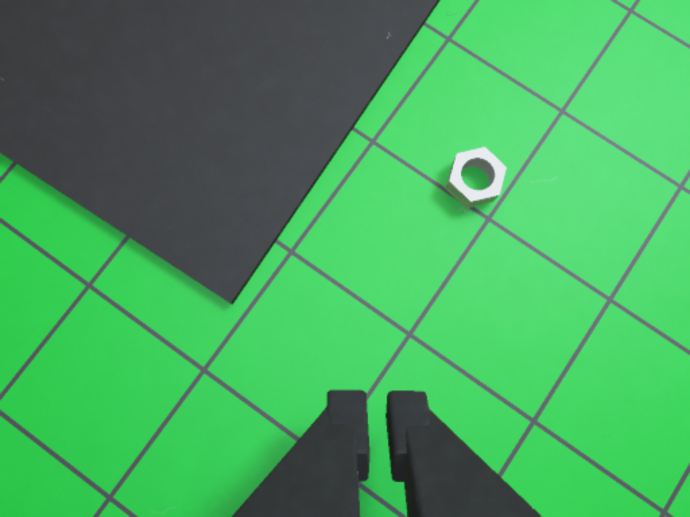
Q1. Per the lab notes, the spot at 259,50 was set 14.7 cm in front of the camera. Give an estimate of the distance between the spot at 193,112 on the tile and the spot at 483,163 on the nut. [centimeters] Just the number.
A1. 6.6

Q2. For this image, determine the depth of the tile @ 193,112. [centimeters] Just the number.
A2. 14.4

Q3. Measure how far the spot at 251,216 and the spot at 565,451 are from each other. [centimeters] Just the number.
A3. 8.3

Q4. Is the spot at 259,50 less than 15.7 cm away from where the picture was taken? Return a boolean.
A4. True

